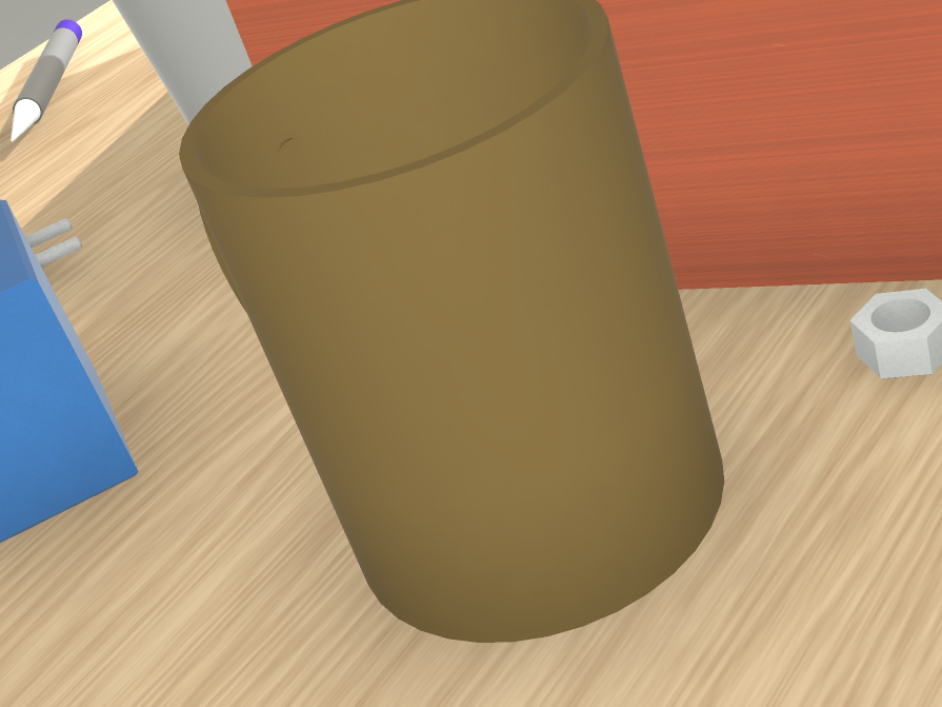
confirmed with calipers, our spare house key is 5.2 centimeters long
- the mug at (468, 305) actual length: 13.3 centimeters.
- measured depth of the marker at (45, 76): 66 centimeters.
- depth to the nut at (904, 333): 32.4 centimeters.
